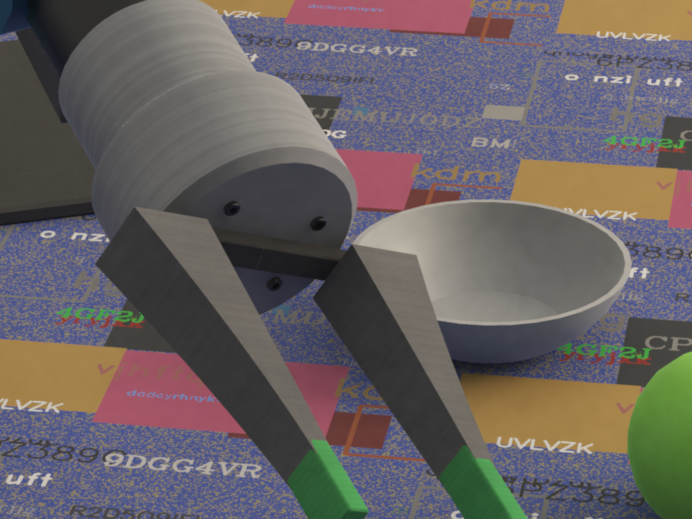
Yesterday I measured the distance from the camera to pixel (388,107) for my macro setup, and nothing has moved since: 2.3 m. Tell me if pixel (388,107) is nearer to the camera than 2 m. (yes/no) no
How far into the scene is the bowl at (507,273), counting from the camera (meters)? 2
